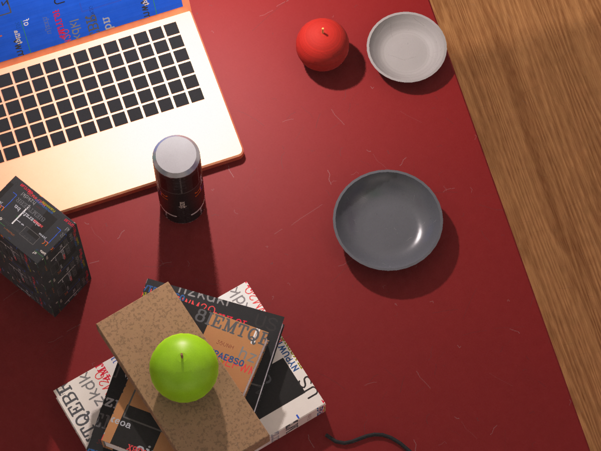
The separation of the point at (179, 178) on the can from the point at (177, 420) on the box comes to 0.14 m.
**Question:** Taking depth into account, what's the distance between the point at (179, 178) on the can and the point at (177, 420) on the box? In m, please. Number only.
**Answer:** 0.14

